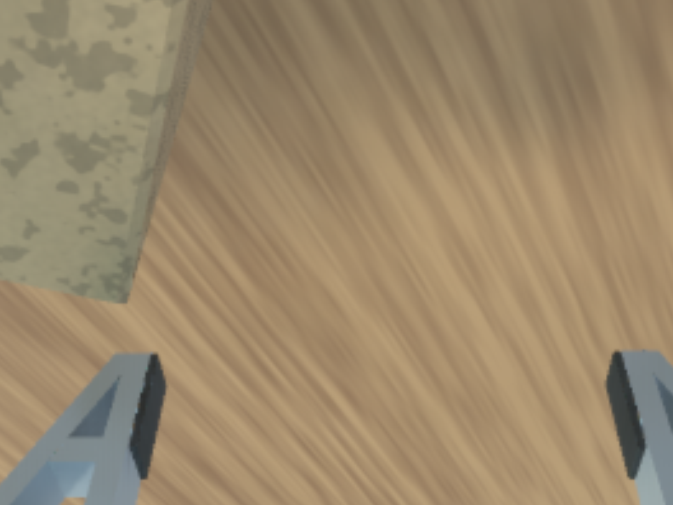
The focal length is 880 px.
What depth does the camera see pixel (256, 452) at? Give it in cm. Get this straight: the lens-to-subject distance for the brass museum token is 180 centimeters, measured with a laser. 21.8 cm
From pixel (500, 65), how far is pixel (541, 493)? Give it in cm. 13 cm
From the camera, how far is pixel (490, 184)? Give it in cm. 15.3 cm
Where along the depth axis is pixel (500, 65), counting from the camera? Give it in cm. 13.4 cm
